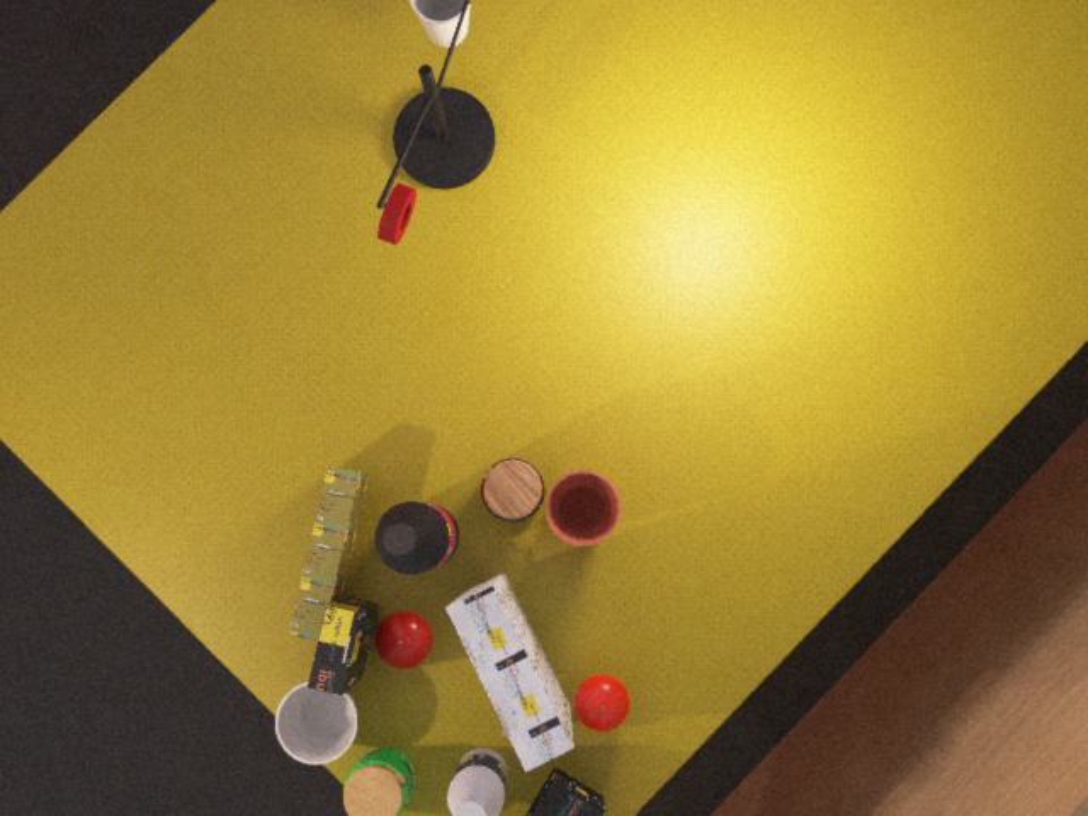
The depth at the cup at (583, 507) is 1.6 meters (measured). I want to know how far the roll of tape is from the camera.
~1.44 meters
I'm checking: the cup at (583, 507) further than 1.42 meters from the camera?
yes
